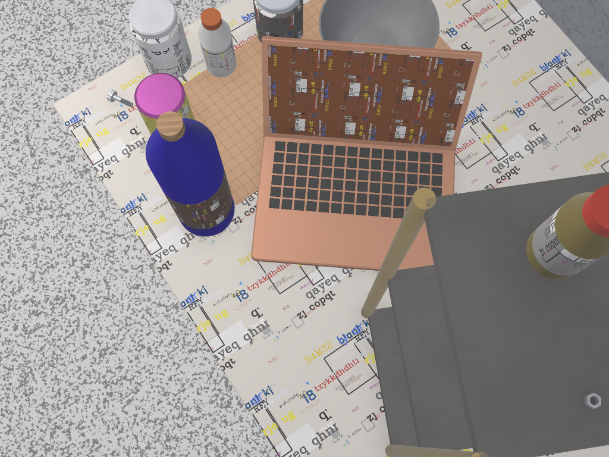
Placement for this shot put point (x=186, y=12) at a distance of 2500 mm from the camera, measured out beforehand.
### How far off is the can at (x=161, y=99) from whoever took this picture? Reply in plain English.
The scene depth at the can at (x=161, y=99) is 1317 mm.

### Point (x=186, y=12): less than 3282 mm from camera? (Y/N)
Y.

